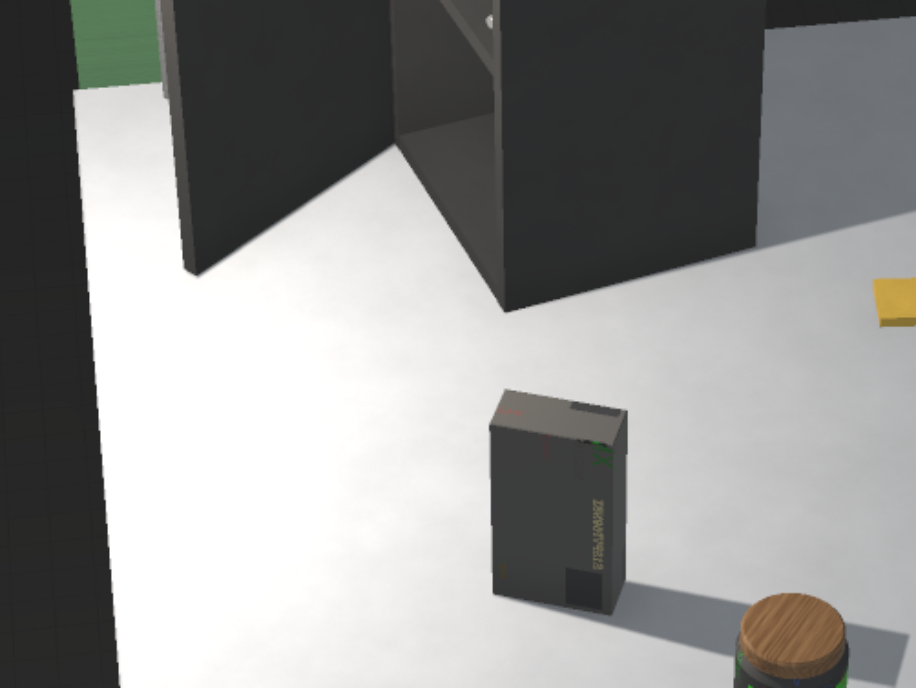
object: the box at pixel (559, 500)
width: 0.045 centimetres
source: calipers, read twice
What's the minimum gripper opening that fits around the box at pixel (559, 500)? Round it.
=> That 0.045 centimetres doesn't fit this picture. I'd estimate 9 centimetres.
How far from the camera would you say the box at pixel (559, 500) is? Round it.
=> It's 238 centimetres away.
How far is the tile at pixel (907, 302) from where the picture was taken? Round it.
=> 271 centimetres, roughly.
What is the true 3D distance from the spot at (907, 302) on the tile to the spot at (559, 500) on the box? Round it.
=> My estimate is 44 centimetres.
